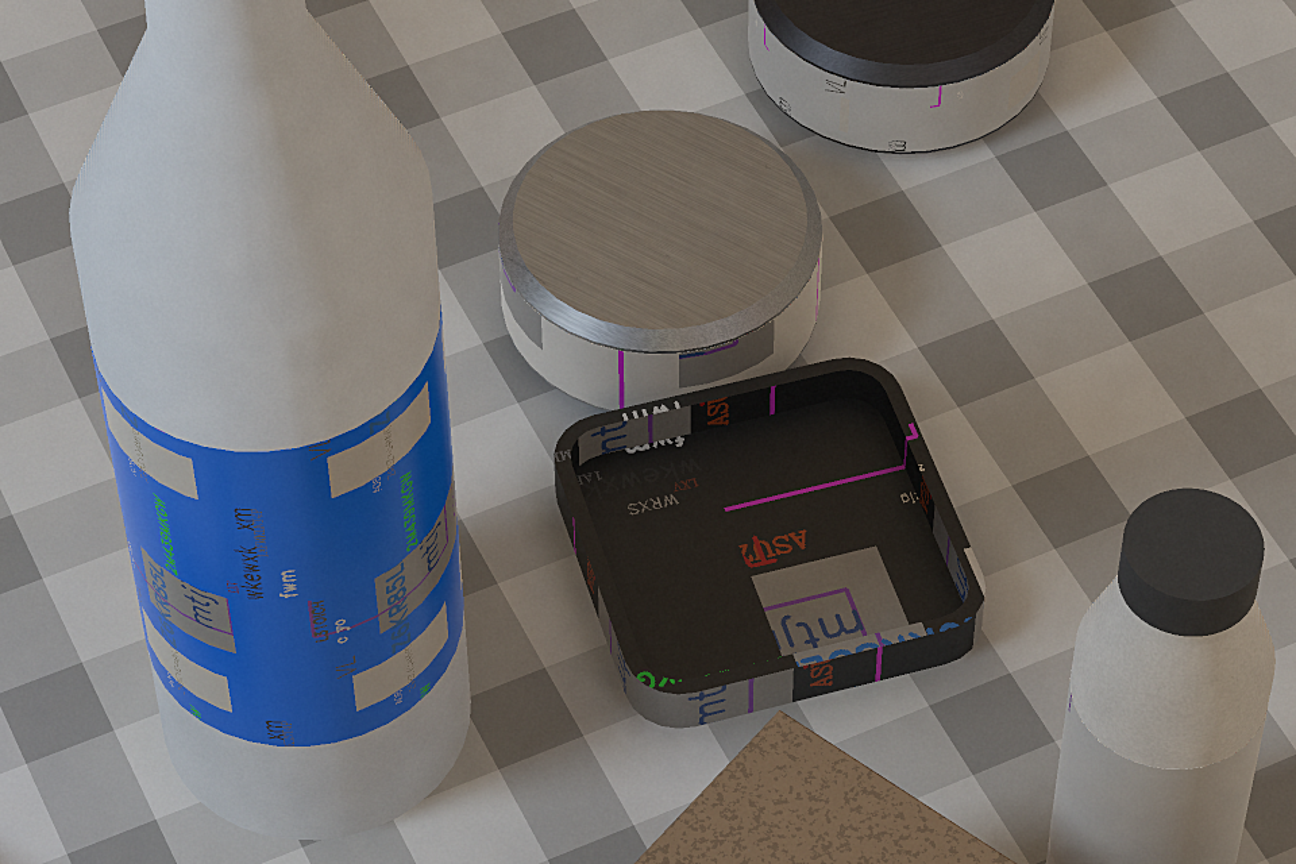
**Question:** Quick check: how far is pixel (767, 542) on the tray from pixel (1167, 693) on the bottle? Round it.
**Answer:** About 17 cm apart.

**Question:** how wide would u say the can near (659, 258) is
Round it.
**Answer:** About 9 cm.

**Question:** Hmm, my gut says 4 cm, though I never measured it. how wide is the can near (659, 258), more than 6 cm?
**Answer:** Yes.

